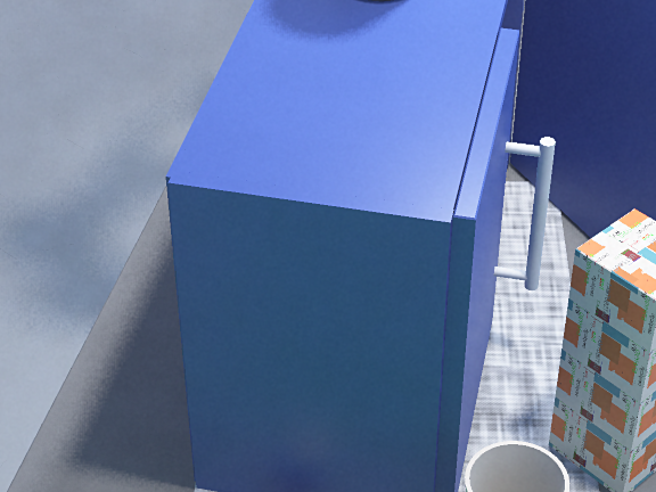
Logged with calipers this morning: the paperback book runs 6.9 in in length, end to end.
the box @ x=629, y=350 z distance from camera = 39.8 in
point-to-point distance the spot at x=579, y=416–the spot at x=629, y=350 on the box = 3.9 in
